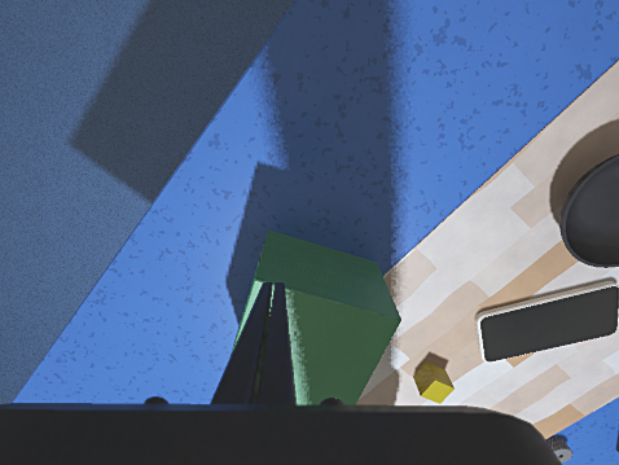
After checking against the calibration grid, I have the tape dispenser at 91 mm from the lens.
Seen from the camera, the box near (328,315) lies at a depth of 235 mm.
